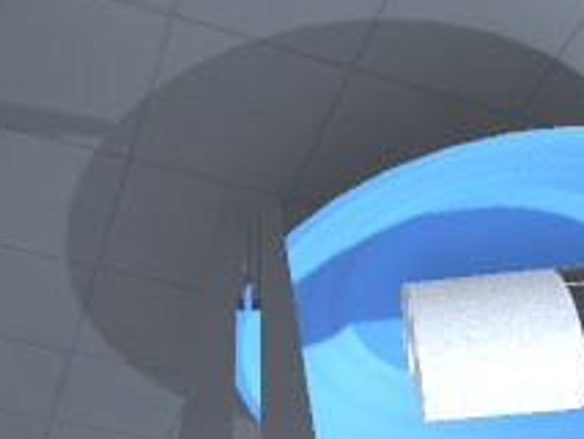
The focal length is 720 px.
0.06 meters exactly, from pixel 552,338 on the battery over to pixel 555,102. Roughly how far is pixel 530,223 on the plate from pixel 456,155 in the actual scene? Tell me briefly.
Straight line: 0.056 meters.

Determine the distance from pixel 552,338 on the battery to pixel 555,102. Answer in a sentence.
It comes to 0.06 meters.

